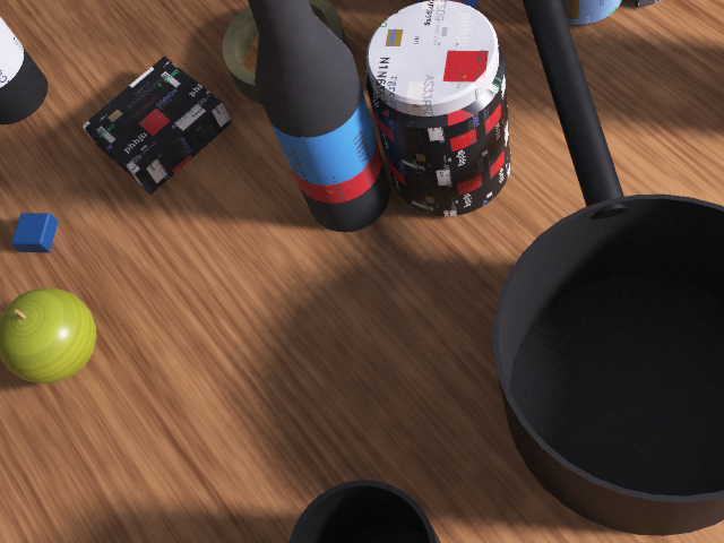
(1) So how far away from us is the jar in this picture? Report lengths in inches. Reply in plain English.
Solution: The camera sees the jar at a depth of 20 inches.
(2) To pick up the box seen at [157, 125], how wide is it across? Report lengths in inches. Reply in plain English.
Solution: The true width of the box seen at [157, 125] is 3 inches.
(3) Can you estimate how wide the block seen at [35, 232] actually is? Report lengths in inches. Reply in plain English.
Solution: In reality, the block seen at [35, 232] is 1 inch wide.
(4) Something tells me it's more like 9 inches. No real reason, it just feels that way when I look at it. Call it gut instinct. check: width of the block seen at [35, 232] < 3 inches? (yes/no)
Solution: Yes
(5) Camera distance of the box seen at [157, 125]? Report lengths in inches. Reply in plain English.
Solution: Measured from the camera, the box seen at [157, 125] is 27 inches away.
